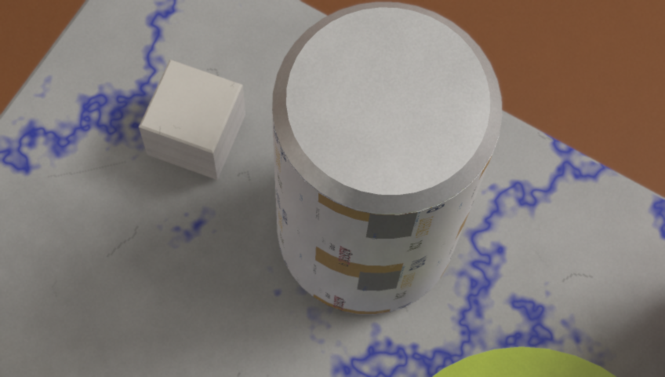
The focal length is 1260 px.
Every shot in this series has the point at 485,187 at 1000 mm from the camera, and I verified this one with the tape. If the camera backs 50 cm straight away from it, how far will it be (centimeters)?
Going by the figure you gave, it's 150 cm.
